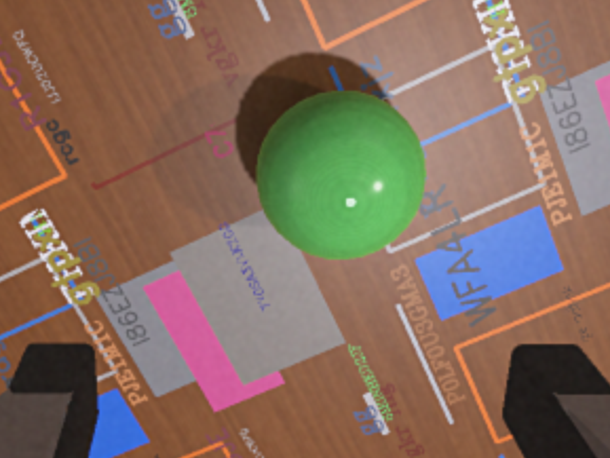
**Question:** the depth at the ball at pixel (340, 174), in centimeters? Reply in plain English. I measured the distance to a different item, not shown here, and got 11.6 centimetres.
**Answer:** The range from the camera to the ball at pixel (340, 174) is 26.5 centimetres.

